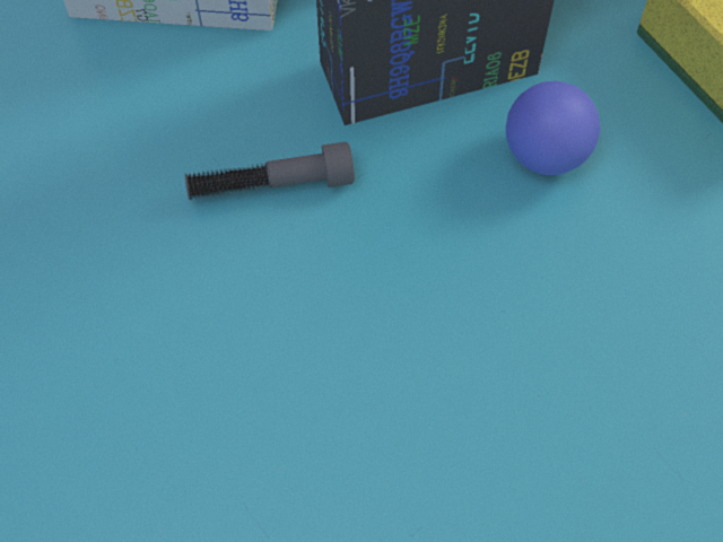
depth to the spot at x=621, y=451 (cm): 42
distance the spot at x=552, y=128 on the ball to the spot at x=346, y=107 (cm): 9
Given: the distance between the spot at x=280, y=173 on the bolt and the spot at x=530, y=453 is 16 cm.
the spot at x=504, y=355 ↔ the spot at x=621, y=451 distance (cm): 6
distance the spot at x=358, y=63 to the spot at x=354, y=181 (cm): 5
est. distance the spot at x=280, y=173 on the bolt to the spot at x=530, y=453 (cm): 16
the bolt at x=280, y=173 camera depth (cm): 48
